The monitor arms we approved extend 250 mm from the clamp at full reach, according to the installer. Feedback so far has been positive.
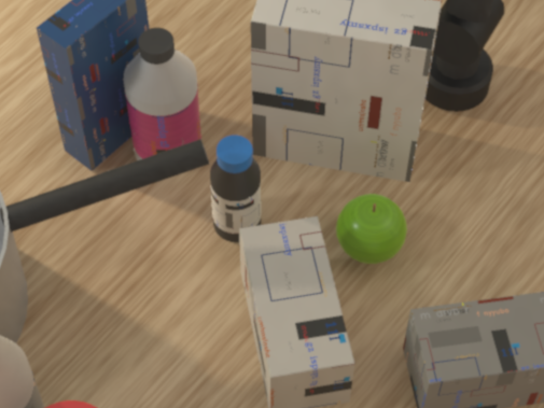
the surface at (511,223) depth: 1115 mm.
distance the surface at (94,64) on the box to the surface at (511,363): 425 mm.
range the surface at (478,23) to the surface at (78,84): 359 mm.
